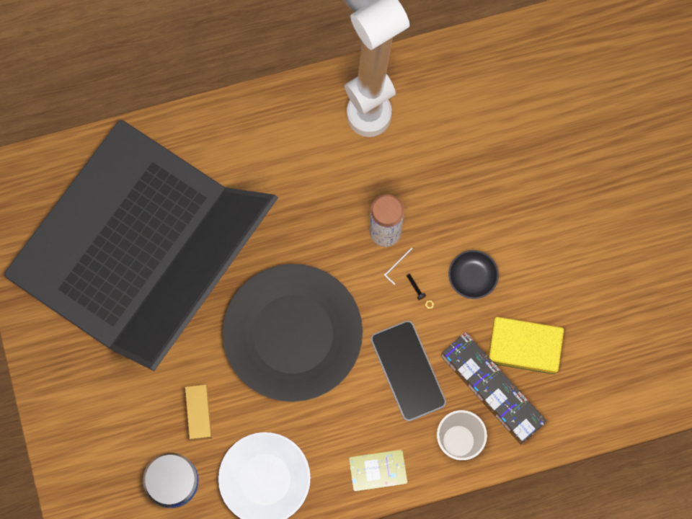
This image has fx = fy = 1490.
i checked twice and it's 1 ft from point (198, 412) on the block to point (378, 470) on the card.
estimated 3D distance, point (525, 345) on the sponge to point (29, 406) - 2.7 ft
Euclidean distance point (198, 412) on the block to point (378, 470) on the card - 1 ft
